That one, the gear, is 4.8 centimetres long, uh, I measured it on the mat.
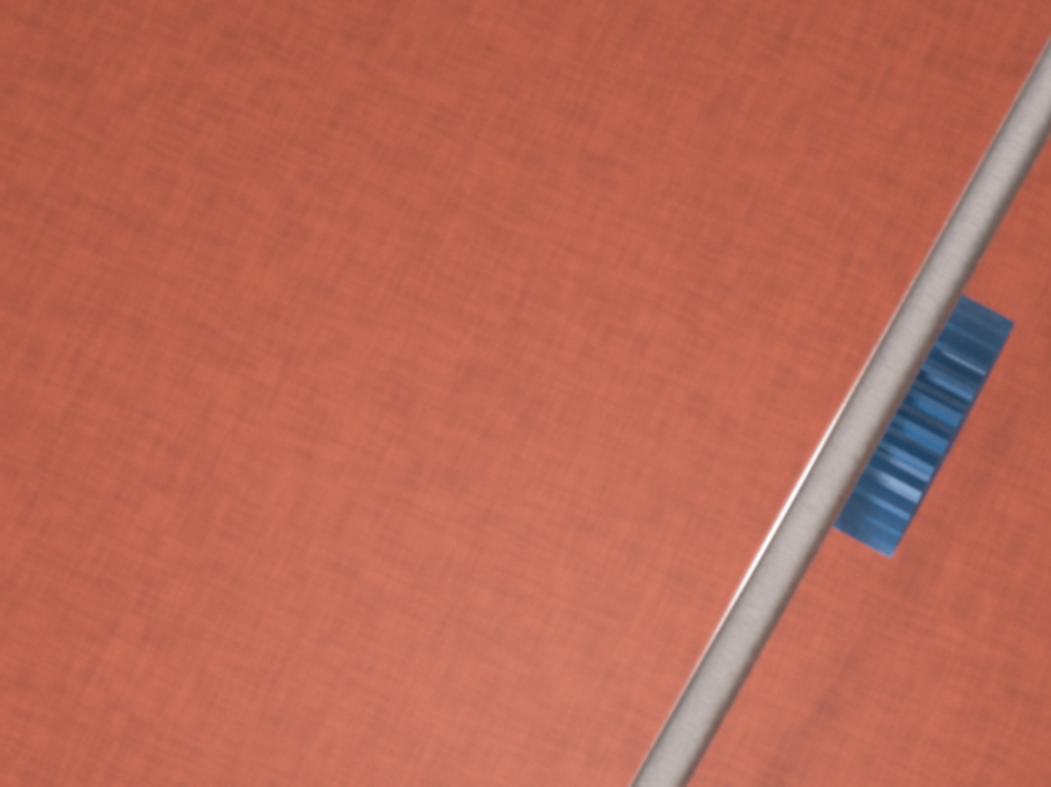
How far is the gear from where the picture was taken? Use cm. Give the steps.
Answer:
Actual size = 4.8 cm (given)
Opposite edges: (862, 542), (991, 309)
Size in pixels = sqrt((991 - 862)^2 + (542 - 309)^2) = 266 px
Focal length: about 3580 px
Distance = focal length * actual size / size in pixels = 3580 * 4.8 / 266 = 64.6 cm
